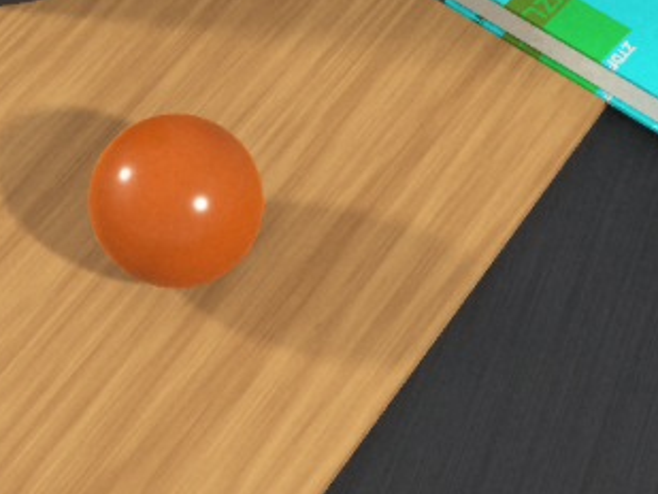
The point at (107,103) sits 12 in from the camera.
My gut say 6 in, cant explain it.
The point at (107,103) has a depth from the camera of 12 in.
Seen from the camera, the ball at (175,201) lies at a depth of 10 in.
